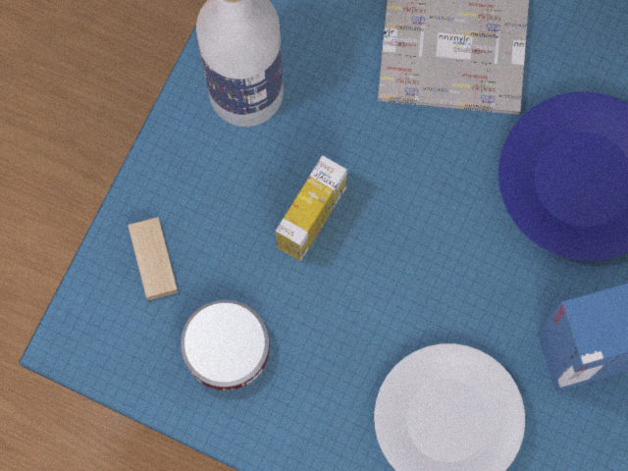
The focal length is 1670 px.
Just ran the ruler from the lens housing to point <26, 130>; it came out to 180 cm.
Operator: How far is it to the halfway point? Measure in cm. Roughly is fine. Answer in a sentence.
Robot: Going by the figure you gave, it's 90 cm.
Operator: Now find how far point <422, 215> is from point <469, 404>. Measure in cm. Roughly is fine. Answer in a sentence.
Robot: It comes to 15 cm.
